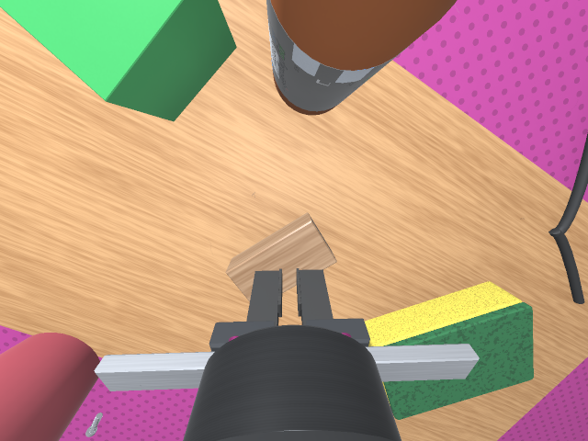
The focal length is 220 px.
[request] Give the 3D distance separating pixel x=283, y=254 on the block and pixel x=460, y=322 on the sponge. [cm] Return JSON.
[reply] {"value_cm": 13.8}
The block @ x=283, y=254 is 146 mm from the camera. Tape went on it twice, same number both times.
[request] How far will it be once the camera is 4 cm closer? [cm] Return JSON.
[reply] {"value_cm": 10.6}
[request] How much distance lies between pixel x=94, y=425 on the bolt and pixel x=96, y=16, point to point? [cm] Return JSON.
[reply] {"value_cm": 30.6}
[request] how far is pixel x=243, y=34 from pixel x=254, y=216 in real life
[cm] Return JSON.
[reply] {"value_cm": 10.9}
